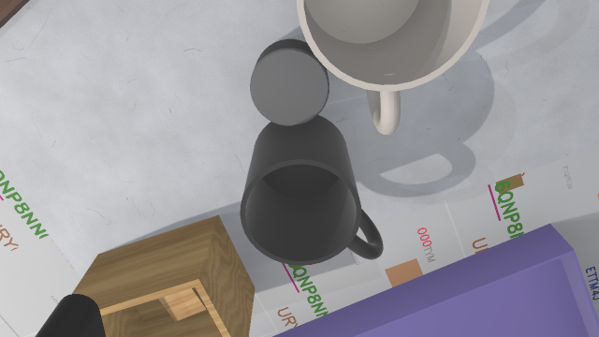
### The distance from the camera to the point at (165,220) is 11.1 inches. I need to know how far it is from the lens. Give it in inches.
11.1

